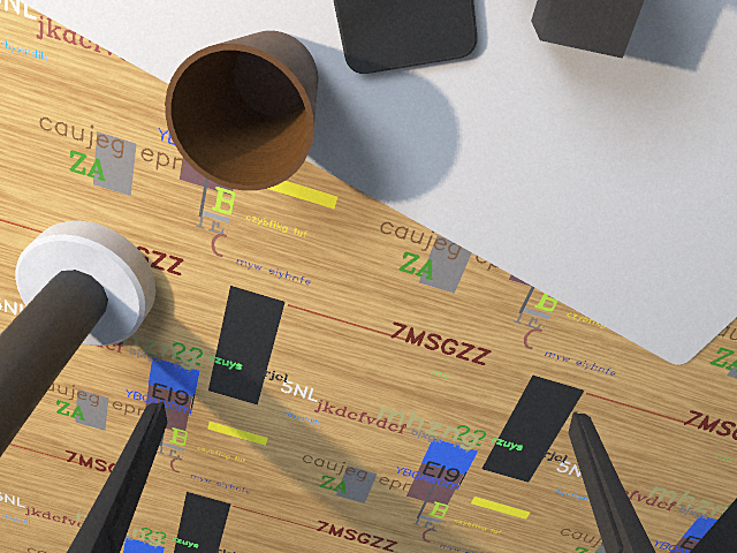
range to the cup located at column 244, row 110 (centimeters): 40.1
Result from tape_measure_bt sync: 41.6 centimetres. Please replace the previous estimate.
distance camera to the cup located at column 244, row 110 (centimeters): 41.6
